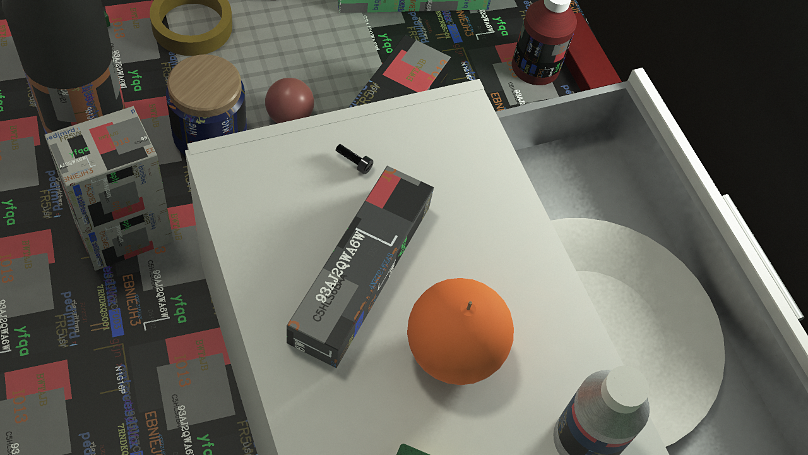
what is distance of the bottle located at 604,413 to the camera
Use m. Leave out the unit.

0.673

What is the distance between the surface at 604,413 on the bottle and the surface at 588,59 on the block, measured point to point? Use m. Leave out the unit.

0.651

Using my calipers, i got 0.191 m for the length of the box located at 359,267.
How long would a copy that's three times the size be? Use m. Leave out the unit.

0.573

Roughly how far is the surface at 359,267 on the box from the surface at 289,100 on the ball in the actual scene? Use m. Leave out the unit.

0.413

